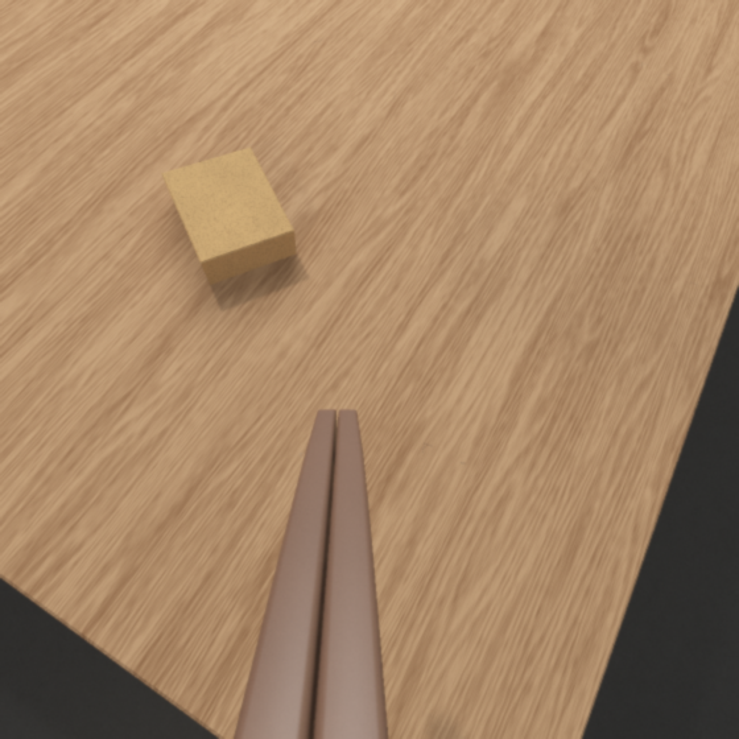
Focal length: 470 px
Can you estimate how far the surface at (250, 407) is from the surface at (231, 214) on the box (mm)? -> 117
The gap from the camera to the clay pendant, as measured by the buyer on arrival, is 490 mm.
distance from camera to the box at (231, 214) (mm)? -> 282
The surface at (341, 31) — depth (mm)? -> 383
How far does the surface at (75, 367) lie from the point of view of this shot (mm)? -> 267
